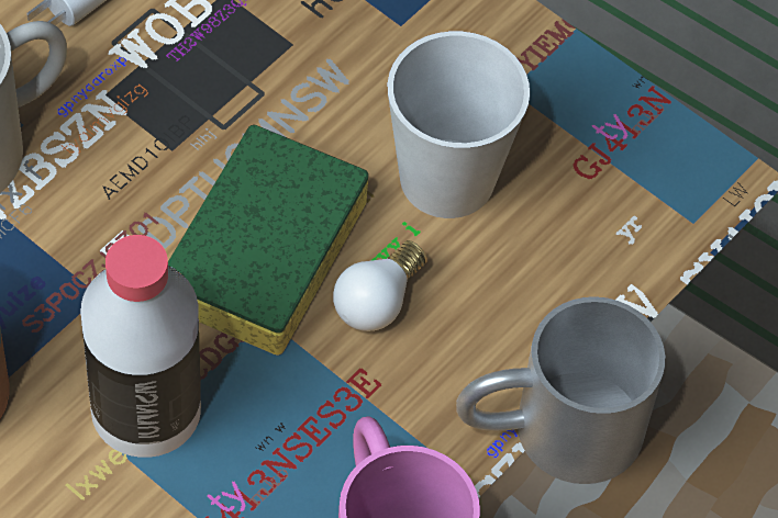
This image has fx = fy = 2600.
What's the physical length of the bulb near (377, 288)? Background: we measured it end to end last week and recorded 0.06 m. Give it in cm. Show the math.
Physical span = 6.0 cm, as given
So the length is 6.0 cm.
